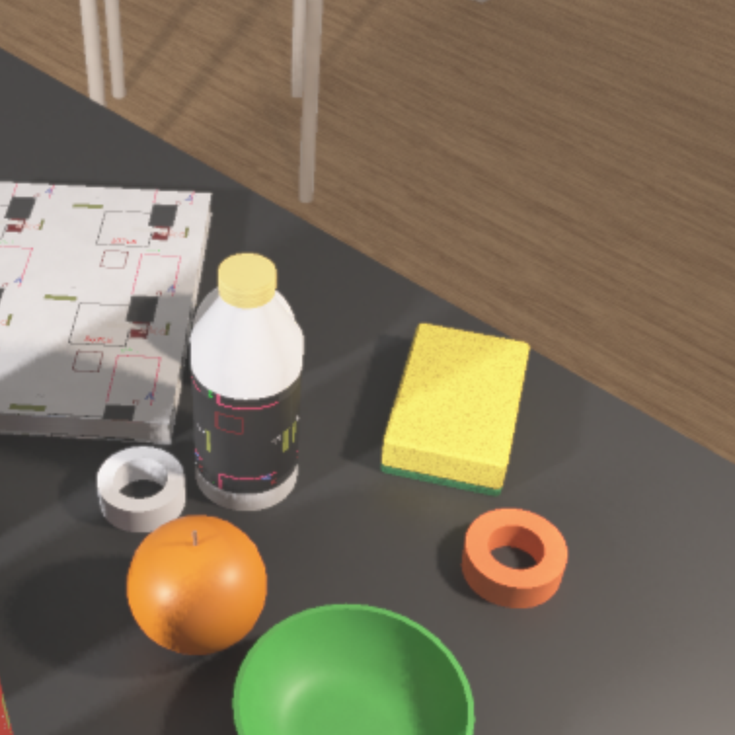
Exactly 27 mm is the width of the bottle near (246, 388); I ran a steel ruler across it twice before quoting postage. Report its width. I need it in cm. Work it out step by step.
Actual span ≈ 2.7 cm (as stated)
Answer: 2.7 cm
